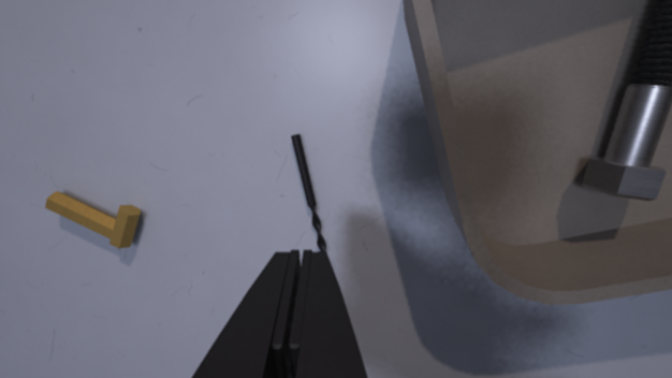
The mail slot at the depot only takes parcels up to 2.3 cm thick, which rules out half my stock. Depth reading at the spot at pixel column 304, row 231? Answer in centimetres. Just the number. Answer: 14.9
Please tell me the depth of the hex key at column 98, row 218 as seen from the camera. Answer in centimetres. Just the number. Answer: 15.4
